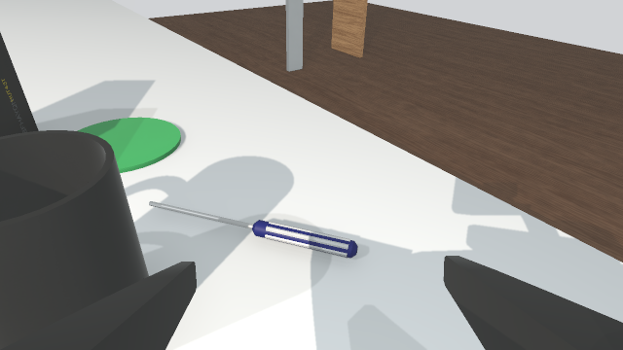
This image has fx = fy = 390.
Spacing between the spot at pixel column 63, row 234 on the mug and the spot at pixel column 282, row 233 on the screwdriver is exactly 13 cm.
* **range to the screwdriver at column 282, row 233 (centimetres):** 24.6
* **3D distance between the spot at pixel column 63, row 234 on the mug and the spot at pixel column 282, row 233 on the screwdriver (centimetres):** 13
